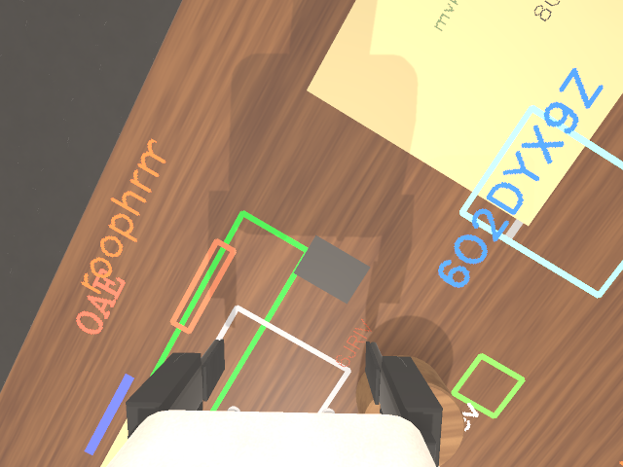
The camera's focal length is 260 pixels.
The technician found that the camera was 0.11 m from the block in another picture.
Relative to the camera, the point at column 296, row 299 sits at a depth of 0.171 m.
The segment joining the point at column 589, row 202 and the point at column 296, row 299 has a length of 0.192 m.
